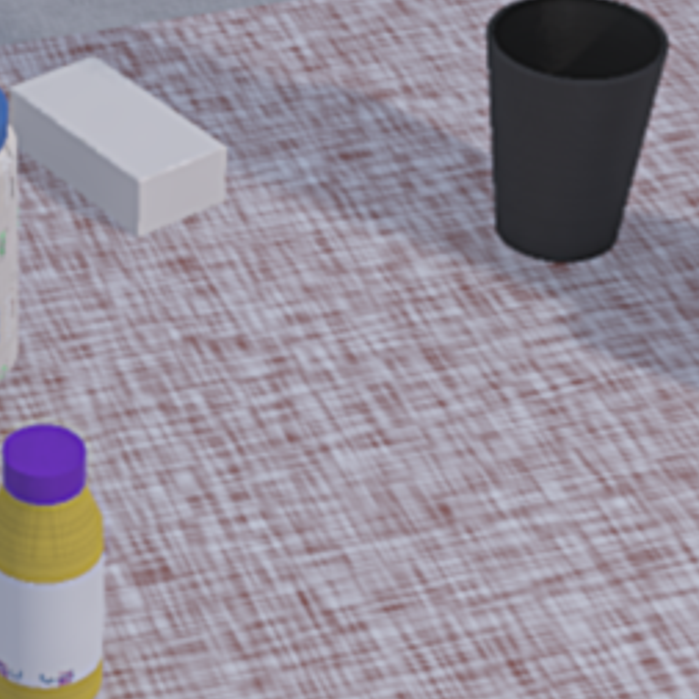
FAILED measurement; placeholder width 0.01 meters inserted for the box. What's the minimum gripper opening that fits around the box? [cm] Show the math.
Distance from the camera ≈ 141.8 cm
Opposite edges: (83, 191), (149, 96)
Apparent span = √((149 − 83)² + (191 − 96)²) = 116 px
Focal length ≈ 3090 px
True span = distance from the camera × apparent span ÷ focal length = 141.8 × 116 ÷ 3090 = 5.3 cm
